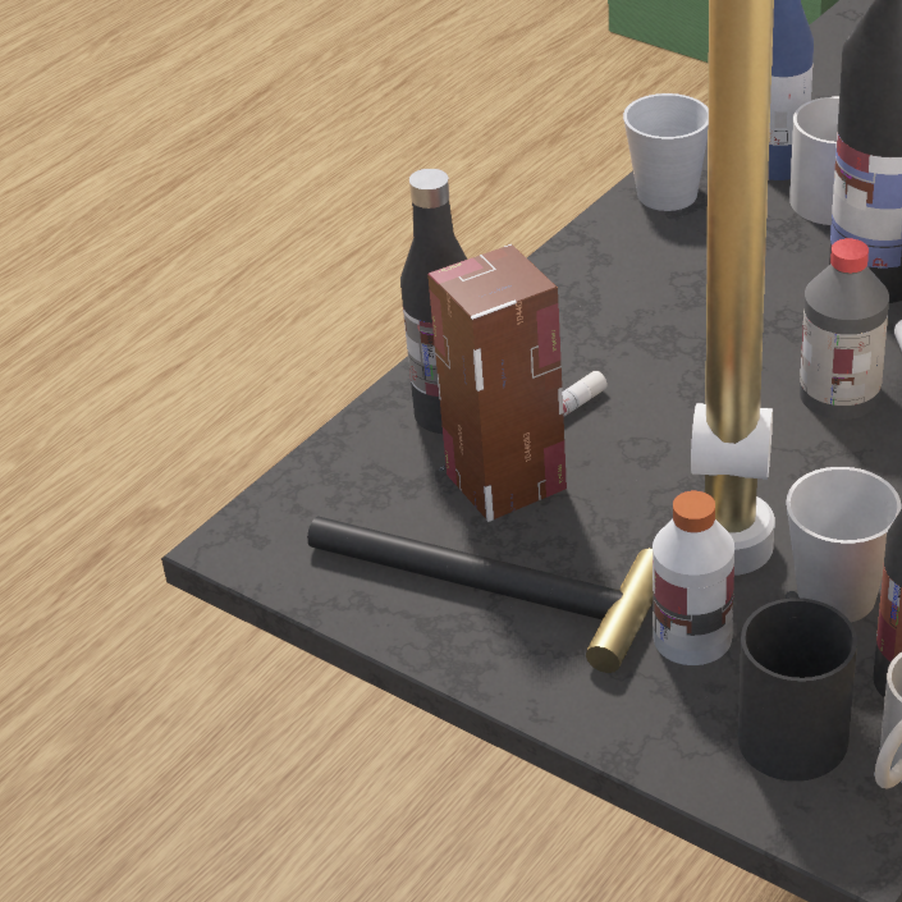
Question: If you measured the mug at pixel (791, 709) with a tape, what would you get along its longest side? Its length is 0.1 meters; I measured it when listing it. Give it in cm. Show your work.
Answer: Actual size = 10.0 cm (your figure)
So the length is 10.0 cm.
